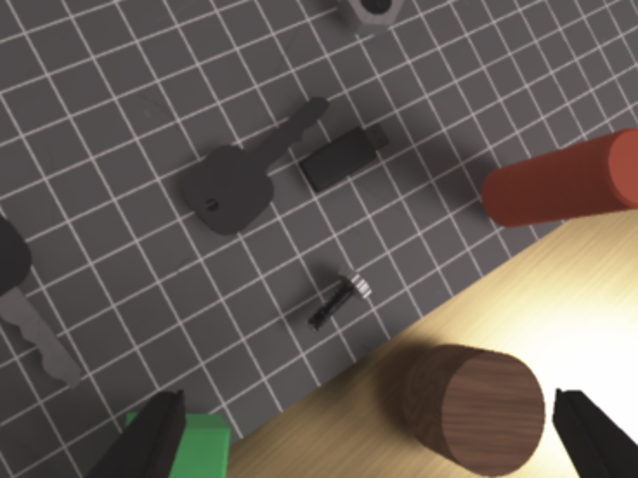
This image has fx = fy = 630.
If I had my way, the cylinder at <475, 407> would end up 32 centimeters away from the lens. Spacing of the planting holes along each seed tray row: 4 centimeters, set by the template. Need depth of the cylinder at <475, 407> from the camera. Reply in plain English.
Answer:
The camera is separated from the cylinder at <475, 407> by 19.4 centimeters.
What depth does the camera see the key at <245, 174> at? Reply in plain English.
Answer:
The distance from the camera to the key at <245, 174> is 20.2 centimeters.
